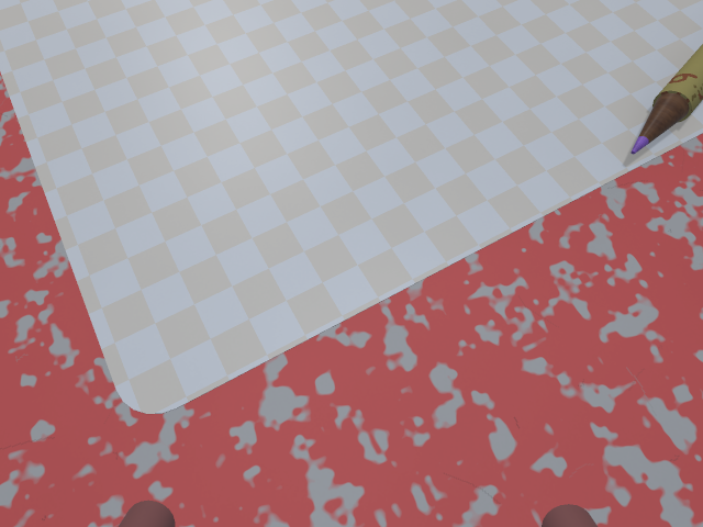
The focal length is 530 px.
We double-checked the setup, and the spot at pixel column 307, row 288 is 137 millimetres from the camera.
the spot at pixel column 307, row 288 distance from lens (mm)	137
